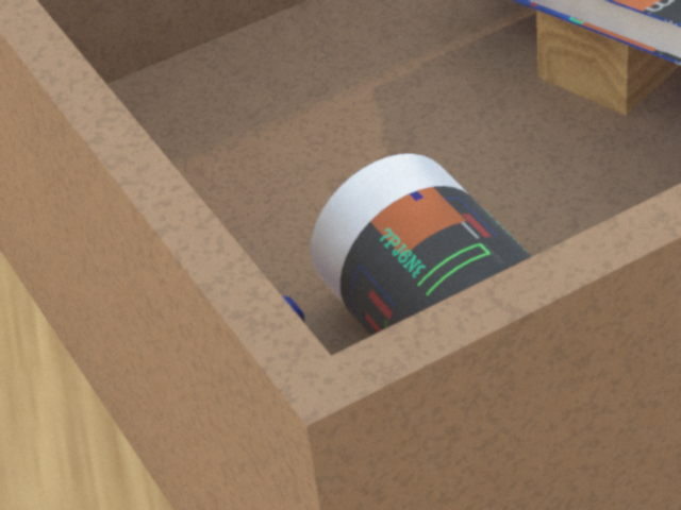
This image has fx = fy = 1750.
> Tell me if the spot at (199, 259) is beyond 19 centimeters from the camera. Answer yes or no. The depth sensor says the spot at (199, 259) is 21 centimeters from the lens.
yes
